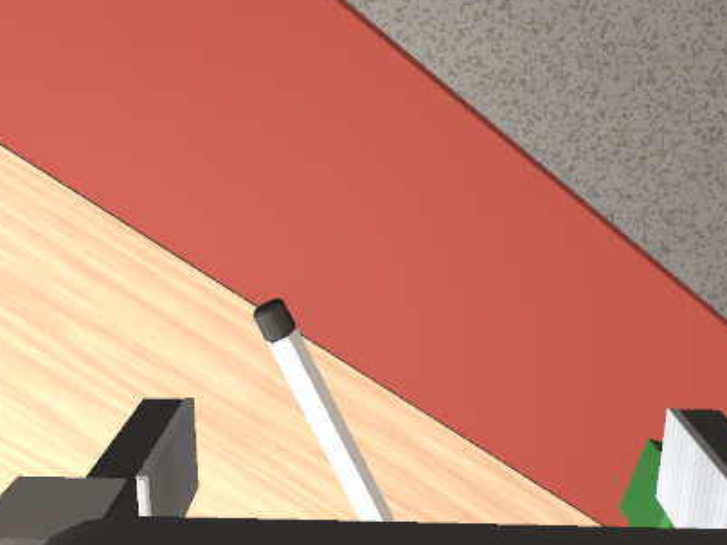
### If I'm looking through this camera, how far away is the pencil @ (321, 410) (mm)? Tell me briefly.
About 212 mm.

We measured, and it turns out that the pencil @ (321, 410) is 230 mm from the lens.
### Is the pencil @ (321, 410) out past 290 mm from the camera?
nope

